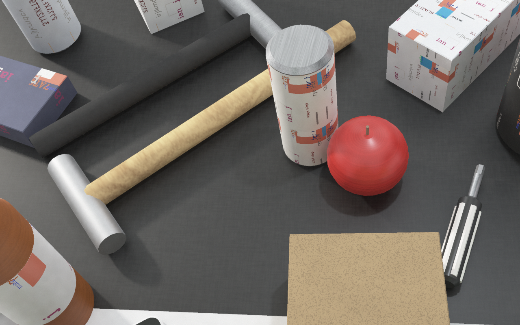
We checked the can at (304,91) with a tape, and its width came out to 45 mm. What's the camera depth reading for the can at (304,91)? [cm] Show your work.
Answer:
Actual size ≈ 4.5 cm (given)
Endpoints: (274, 97), (336, 93)
Apparent size = sqrt((336 - 274)^2 + (97 - 93)^2) = 62 px
Focal length ≈ 600 px
Depth = focal length * actual size / apparent size = 600 * 4.5 / 62 = 43.5 cm
